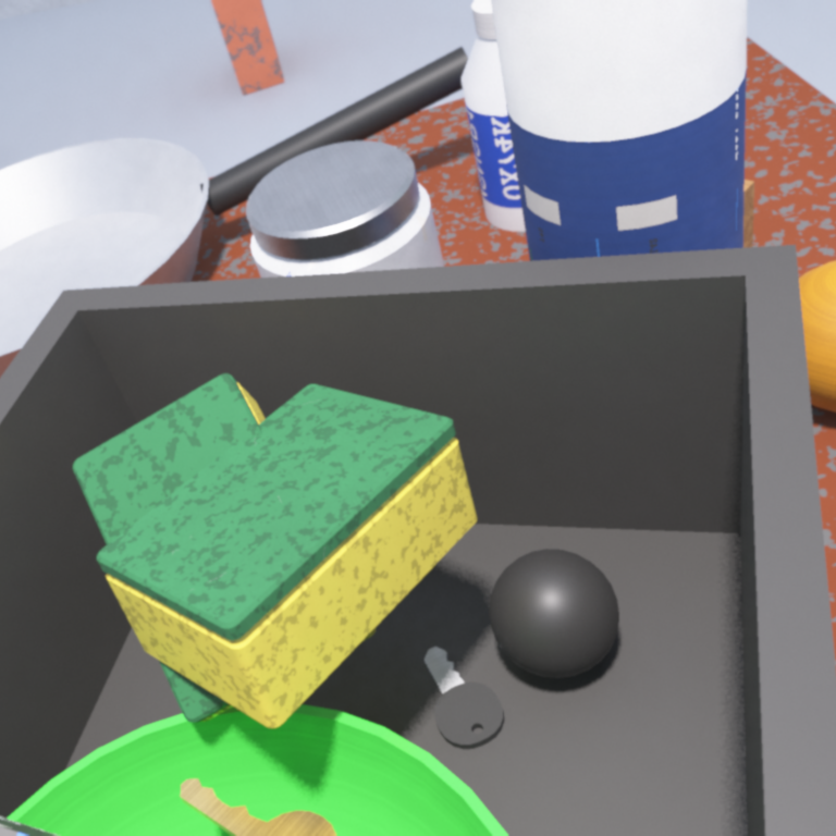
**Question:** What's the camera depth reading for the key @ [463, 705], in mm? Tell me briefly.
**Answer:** I'd estimate 339 mm.

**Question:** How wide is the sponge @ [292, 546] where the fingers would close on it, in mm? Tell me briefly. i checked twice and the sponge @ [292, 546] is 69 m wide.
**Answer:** Roughly 69 mm. The 69 m figure must have the wrong number or unit.

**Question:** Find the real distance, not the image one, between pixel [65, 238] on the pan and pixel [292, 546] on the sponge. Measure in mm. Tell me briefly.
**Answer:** Just about 482 mm.

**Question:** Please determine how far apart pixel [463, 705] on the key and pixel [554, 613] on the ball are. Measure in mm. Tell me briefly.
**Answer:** Around 51 mm, point to point.

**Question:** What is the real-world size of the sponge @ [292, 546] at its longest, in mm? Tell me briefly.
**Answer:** around 102 mm

